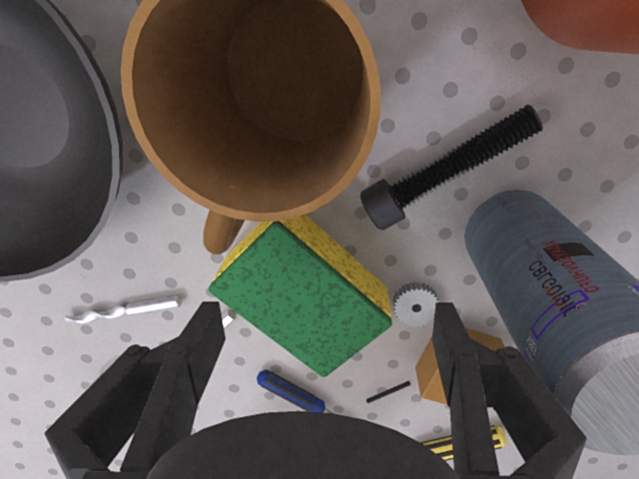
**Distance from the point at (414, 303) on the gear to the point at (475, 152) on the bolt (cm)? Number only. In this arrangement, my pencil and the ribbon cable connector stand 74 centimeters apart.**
10.1

